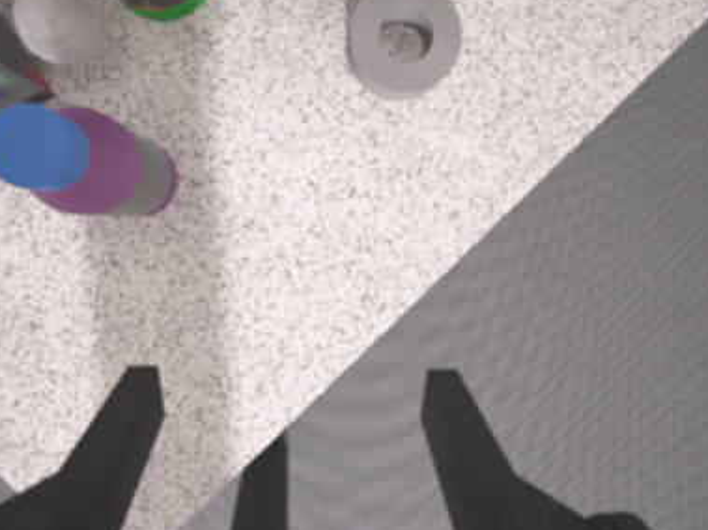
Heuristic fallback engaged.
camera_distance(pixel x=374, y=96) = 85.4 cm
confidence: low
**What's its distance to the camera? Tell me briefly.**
Roughly 26.6 cm from the viewpoint.

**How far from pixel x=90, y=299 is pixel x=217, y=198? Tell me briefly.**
Around 9.8 cm.

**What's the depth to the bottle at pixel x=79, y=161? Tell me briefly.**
Roughly 14.7 cm from the viewpoint.

